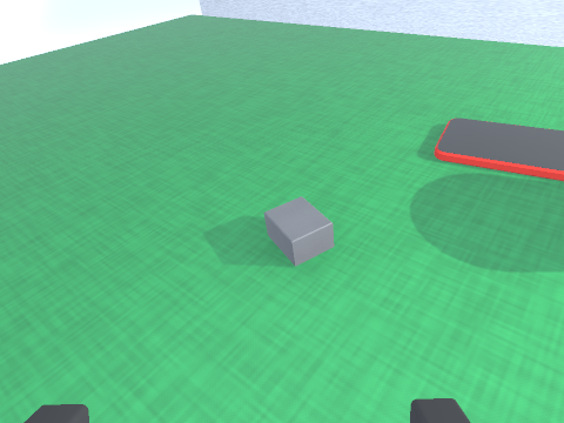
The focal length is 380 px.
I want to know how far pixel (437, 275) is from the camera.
21.4 cm
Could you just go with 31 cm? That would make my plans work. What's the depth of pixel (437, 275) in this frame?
21.4 cm
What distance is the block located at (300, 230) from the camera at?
22.9 cm
